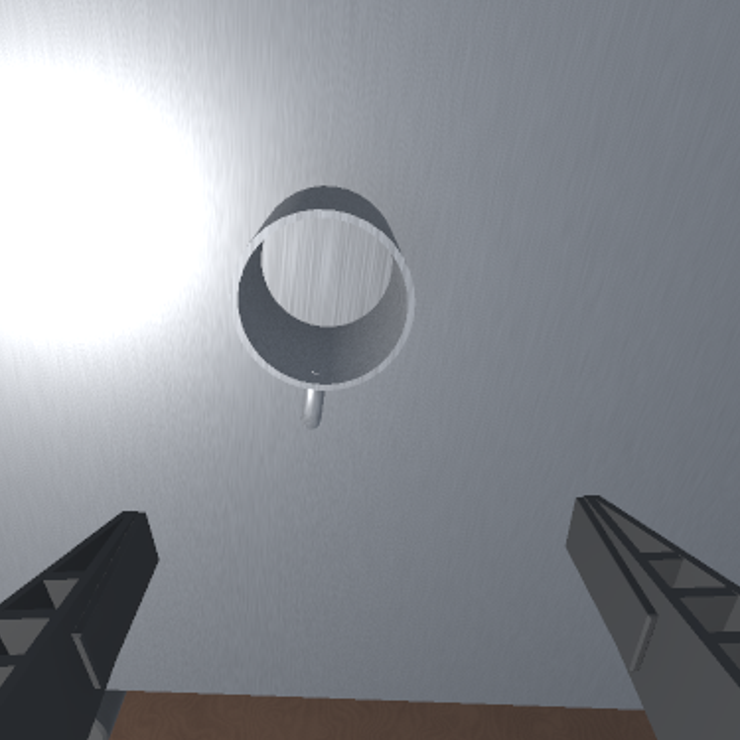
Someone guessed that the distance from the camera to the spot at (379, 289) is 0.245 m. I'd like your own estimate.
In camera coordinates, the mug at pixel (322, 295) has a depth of 0.302 m.
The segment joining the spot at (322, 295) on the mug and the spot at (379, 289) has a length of 0.032 m.
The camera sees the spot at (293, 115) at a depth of 0.271 m.
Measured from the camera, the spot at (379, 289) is 0.302 m away.
